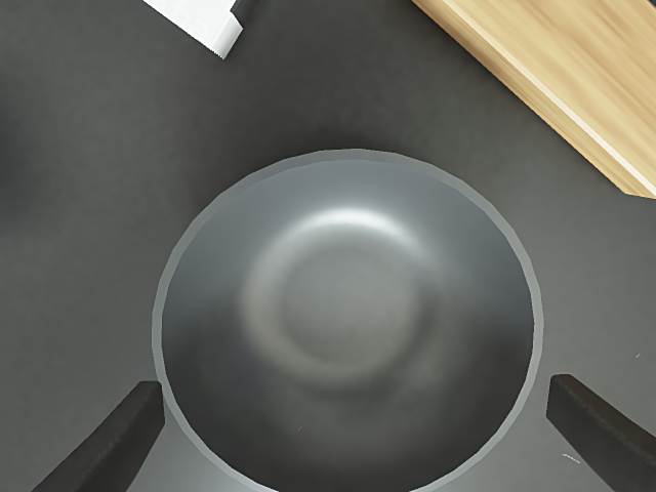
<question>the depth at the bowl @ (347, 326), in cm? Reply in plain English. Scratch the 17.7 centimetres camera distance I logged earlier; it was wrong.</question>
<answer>The bowl @ (347, 326) sits 17.2 centimetres from the camera.</answer>
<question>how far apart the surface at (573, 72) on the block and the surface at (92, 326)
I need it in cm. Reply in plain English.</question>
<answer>Taking depth into account, the surface at (573, 72) on the block and the surface at (92, 326) are 19.7 centimetres apart.</answer>
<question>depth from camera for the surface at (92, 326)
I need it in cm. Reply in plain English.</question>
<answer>The depth of the surface at (92, 326) is 17.5 centimetres.</answer>
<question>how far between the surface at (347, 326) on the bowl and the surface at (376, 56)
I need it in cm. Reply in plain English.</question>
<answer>Between the surface at (347, 326) on the bowl and the surface at (376, 56), the distance is 10.1 centimetres.</answer>
